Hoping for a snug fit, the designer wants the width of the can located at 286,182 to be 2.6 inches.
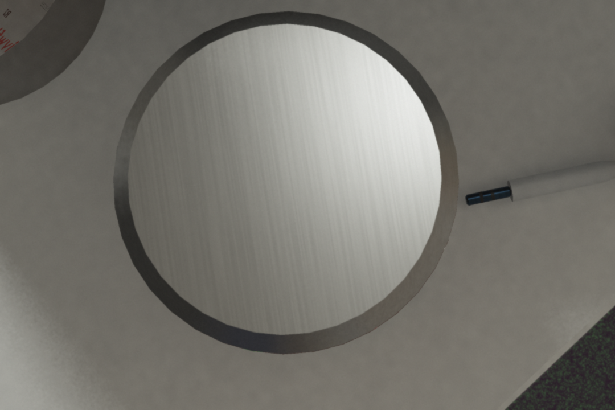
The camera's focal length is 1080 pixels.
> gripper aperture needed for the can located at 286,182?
2.9 inches
